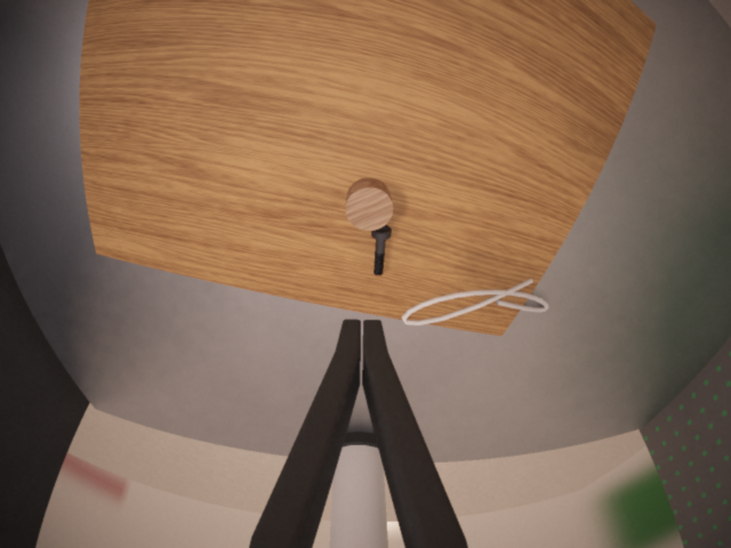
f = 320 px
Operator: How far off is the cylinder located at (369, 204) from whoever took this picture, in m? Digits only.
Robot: 0.214
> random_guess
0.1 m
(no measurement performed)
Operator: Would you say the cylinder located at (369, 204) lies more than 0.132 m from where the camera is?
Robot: Yes.
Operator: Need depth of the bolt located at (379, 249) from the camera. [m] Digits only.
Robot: 0.246
